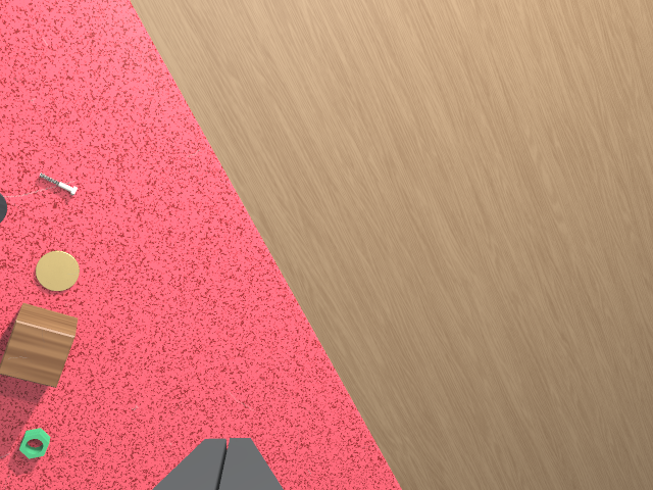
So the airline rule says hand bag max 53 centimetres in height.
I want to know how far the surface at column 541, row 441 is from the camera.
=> 153 centimetres
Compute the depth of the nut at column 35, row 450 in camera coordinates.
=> 41 centimetres
